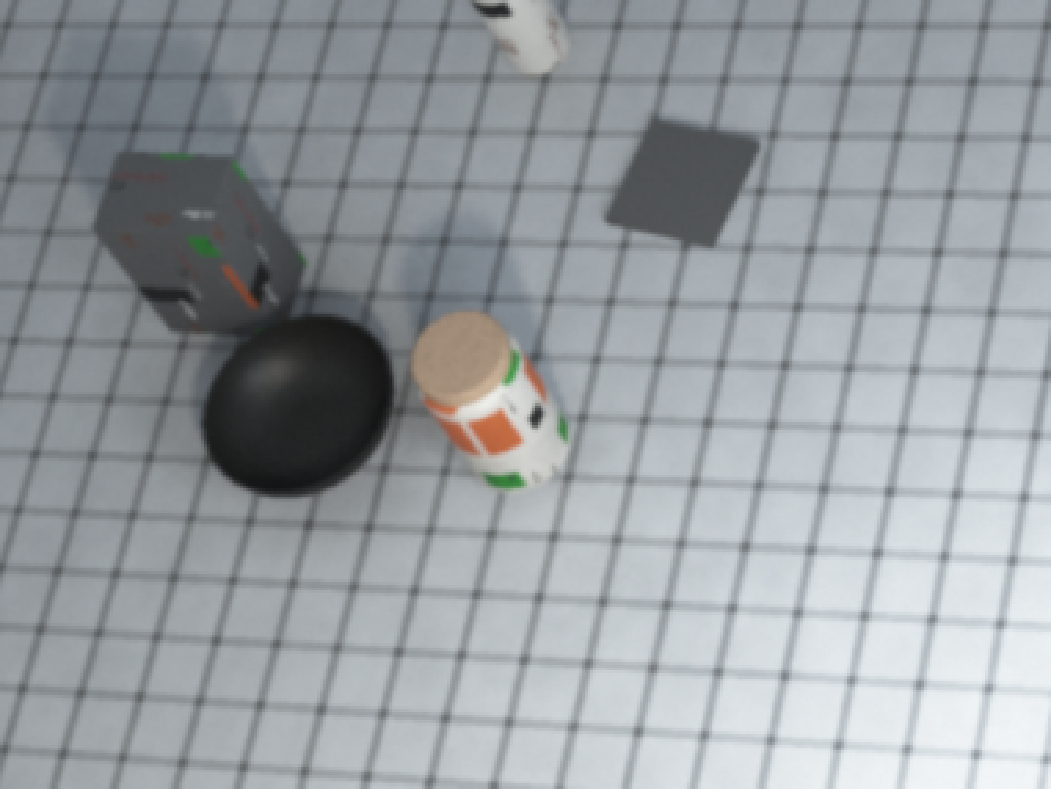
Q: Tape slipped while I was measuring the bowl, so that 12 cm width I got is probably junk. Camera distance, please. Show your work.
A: True size ≈ 14.1 cm
Endpoints: (205, 406), (393, 406)
Size in pixels = 393 - 205 = 188 px
Focal length ≈ 4580 px
Depth = focal length · true size / size in pixels = 4580 · 14.1 / 188 = 343.5 cm
